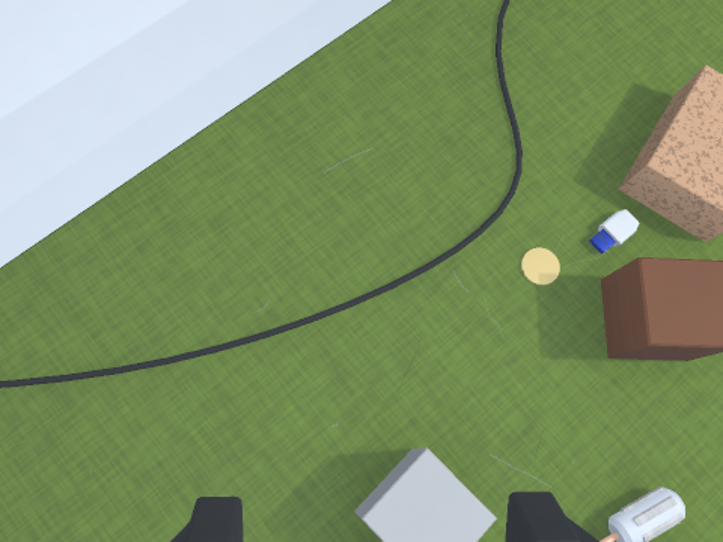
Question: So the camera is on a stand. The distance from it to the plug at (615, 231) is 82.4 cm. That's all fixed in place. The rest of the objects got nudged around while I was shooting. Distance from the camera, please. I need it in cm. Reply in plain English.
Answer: The camera is separated from the plug at (615, 231) by 82.4 cm.

